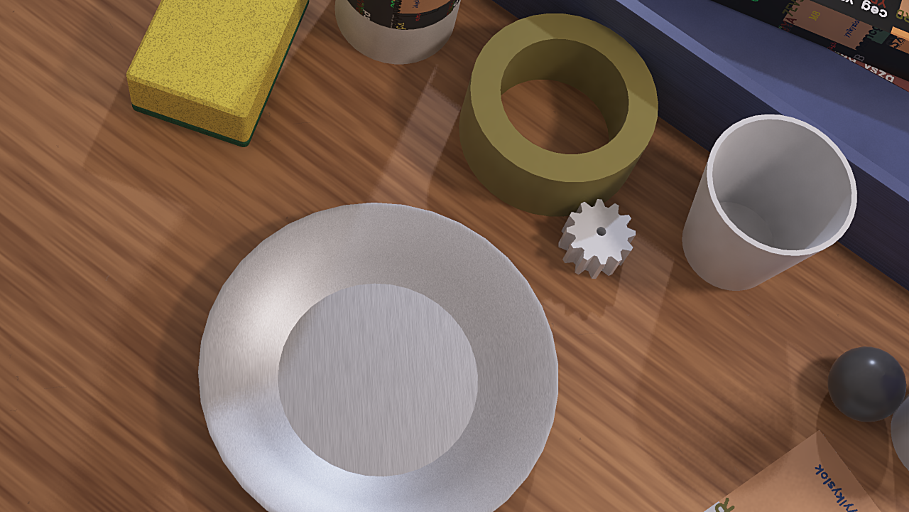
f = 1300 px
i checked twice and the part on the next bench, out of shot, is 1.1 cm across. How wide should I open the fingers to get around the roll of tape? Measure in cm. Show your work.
Distance ≈ 75.0 cm
Edges: (472, 73), (640, 157)
Apparent size = sqrt((640 - 472)^2 + (157 - 73)^2) = 188 px
Real size = distance * apparent size / focal length = 75.0 * 188 / 1300 = 10.8 cm
